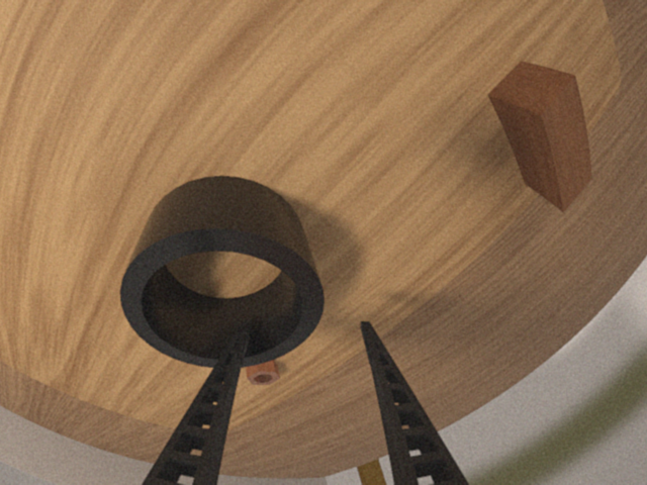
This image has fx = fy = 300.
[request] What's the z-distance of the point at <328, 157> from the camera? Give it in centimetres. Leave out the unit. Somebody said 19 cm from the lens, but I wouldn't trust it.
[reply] 14.5
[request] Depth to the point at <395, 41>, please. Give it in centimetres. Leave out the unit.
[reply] 11.6
